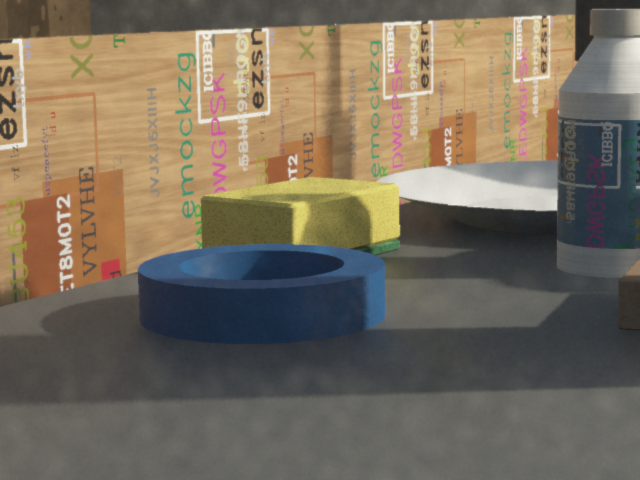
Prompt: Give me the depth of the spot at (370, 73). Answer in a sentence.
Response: Its depth is about 1671 mm.

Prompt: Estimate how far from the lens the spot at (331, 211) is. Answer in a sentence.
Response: It's about 786 mm away.

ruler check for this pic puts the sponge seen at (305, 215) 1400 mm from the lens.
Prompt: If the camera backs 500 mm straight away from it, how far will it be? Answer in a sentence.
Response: Going by the figure you gave, it's 1900 mm.

